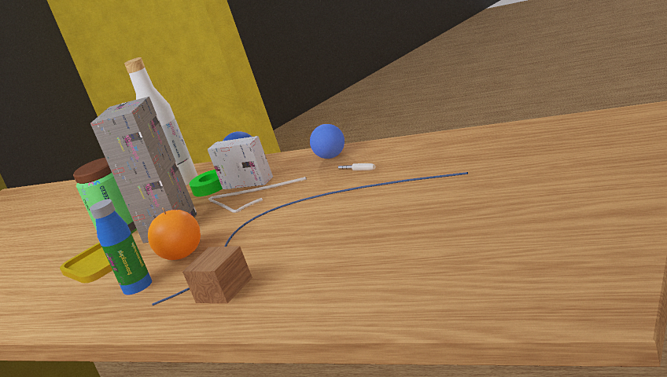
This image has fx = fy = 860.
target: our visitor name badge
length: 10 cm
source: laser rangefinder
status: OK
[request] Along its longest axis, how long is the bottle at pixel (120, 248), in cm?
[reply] 13.2
